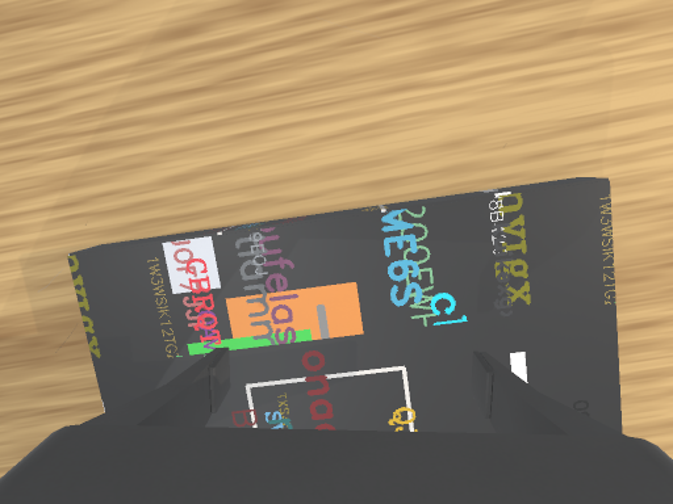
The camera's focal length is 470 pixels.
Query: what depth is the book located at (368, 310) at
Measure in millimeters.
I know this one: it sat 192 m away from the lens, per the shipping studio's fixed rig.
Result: That 192 m doesn't fit this picture. I'd estimate 192mm.
